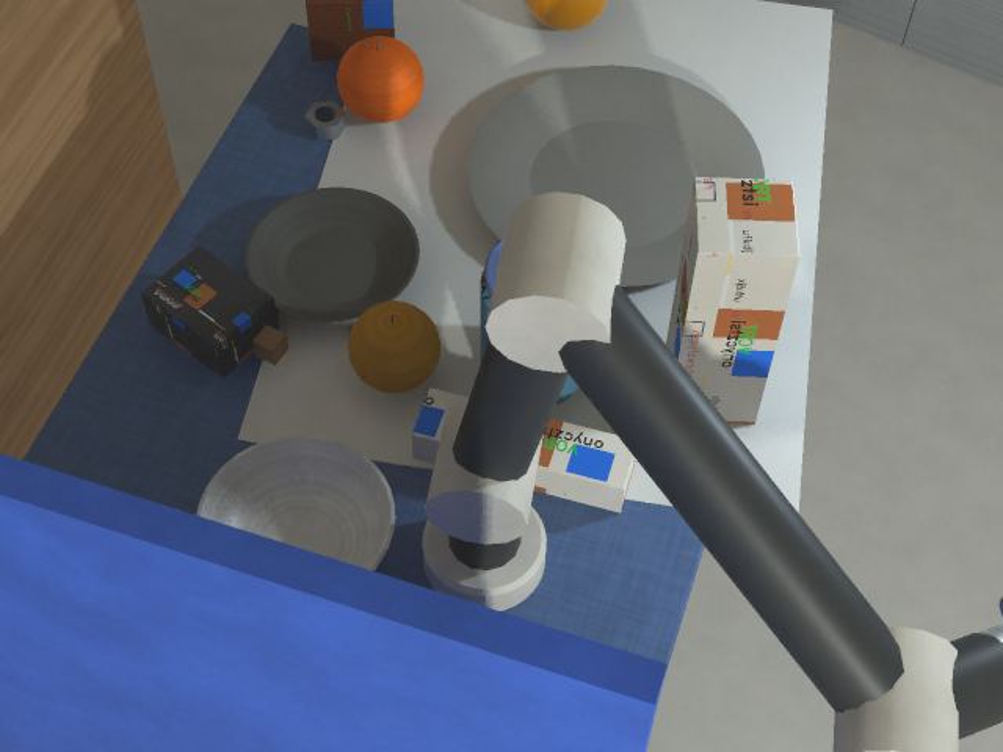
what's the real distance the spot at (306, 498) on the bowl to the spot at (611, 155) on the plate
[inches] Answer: 17.3 inches
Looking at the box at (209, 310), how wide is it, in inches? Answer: 3.6 inches
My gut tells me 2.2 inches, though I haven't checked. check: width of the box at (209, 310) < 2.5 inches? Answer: no
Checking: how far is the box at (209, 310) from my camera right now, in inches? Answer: 48.9 inches
